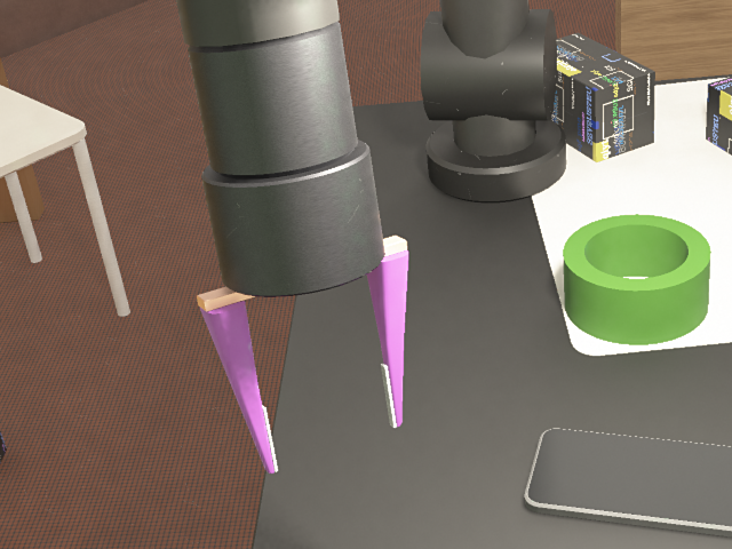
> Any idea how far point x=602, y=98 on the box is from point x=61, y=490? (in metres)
1.479 m.
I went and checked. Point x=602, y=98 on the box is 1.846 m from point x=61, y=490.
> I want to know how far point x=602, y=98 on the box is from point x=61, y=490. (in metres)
1.846 m.
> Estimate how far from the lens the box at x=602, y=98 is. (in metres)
1.368 m.
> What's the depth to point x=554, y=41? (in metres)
1.357 m.
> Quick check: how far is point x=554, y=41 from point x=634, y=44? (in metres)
2.934 m.
